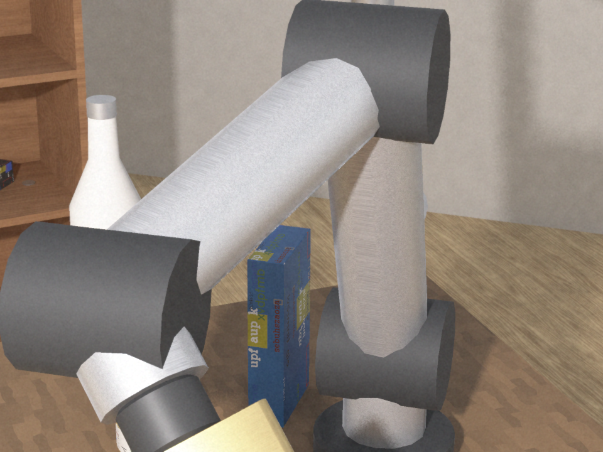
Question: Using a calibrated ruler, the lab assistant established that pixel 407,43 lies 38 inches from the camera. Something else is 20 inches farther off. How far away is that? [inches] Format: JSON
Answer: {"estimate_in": 58}

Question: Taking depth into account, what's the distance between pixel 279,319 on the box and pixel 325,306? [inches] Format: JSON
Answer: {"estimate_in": 3}

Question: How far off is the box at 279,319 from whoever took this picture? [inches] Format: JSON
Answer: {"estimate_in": 50}

